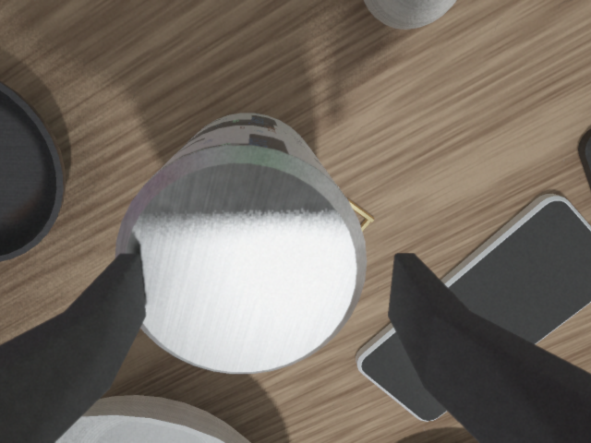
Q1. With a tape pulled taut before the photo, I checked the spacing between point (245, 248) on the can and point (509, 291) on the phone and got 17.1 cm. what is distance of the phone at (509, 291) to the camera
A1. About 22.2 cm.

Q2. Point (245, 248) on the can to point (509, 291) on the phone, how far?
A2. 17.1 cm.

